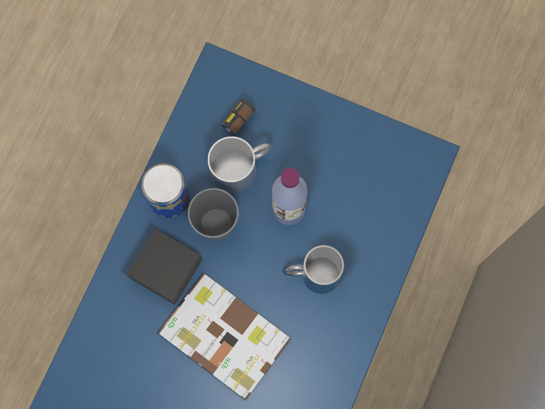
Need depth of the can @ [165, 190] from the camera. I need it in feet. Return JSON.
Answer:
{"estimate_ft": 5.8}
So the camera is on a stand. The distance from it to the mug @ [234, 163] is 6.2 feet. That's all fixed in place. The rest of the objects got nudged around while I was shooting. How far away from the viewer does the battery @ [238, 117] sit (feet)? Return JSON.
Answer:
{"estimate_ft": 6.2}
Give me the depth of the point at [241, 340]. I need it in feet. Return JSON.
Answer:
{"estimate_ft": 5.9}
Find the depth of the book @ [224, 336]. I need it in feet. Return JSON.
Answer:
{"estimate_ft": 5.9}
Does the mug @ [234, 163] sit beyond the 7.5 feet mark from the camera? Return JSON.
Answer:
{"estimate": false}
